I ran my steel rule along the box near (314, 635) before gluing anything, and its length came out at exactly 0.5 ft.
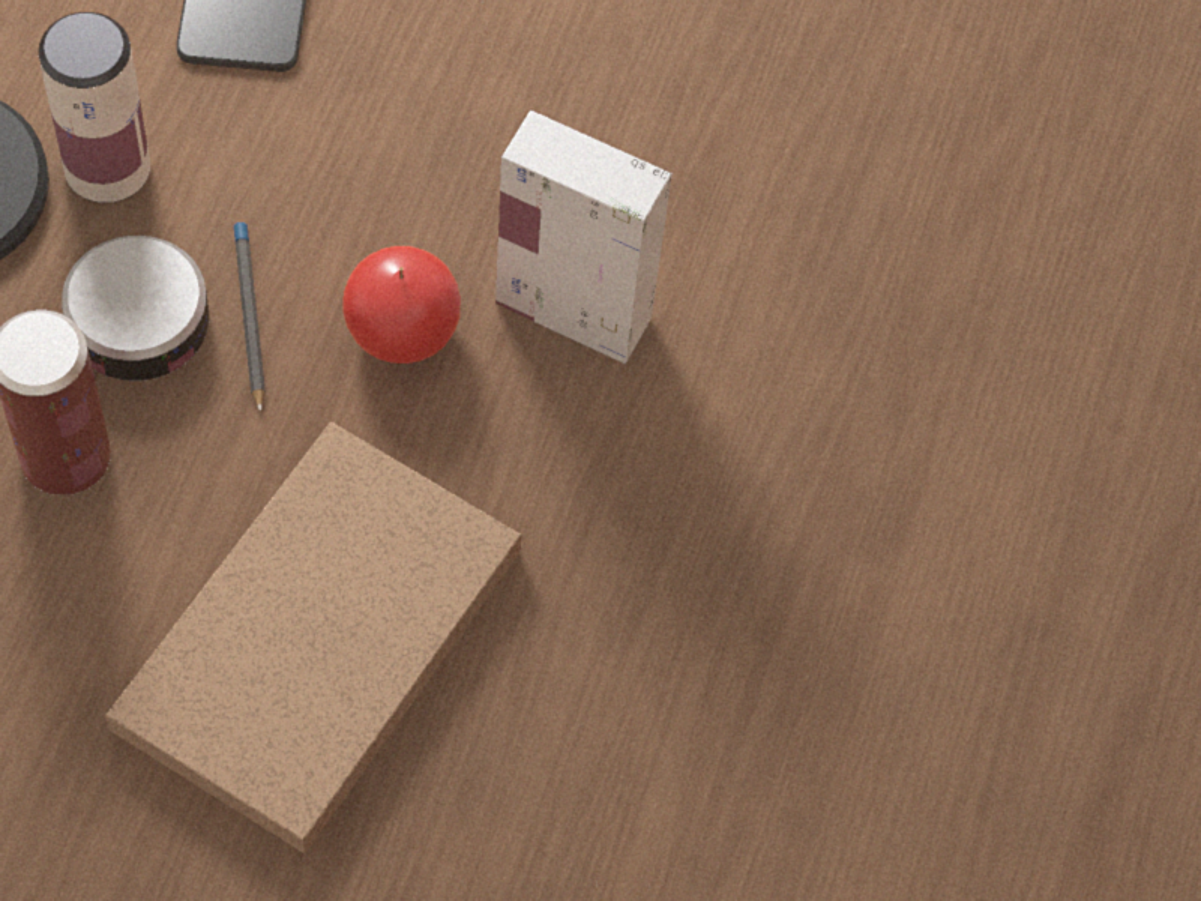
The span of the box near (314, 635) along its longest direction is 0.5 ft.
